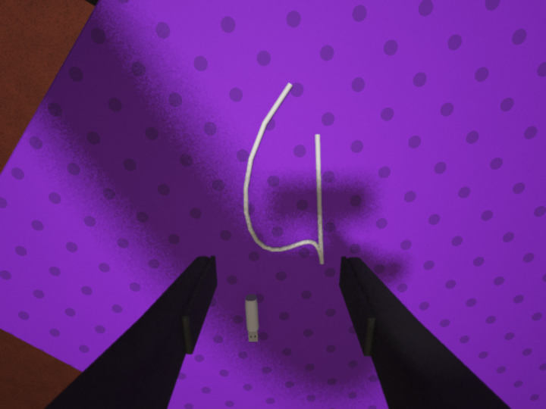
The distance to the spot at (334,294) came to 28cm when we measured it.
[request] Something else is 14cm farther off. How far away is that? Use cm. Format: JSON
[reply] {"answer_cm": 42}
